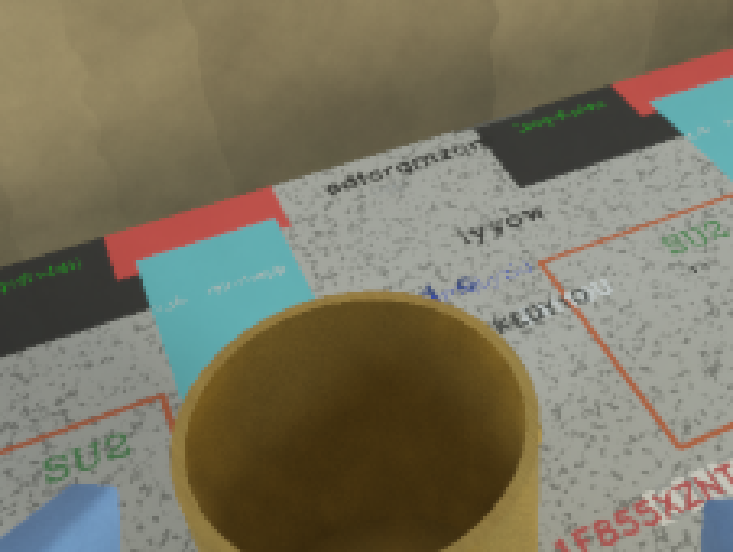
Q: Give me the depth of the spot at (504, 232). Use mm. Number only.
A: 399
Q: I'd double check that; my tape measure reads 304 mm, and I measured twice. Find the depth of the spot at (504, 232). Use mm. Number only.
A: 304
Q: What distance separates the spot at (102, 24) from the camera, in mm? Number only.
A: 537
